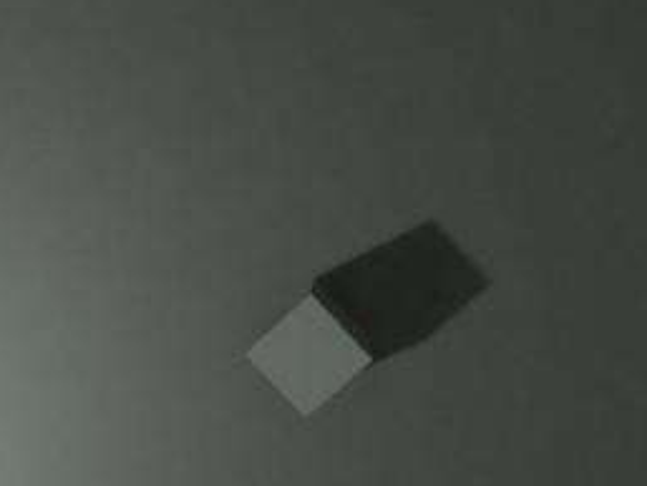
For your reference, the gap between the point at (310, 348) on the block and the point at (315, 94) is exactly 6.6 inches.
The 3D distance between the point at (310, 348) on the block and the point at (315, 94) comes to 6.6 inches.
